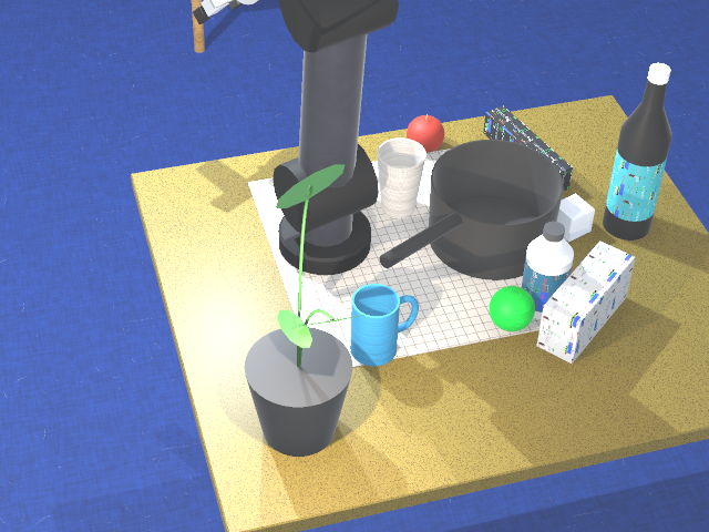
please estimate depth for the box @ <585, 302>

1.95 m

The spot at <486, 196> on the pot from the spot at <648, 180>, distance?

0.27 m

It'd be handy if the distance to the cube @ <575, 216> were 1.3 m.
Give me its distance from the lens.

2.14 m

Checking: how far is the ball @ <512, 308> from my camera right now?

1.97 m

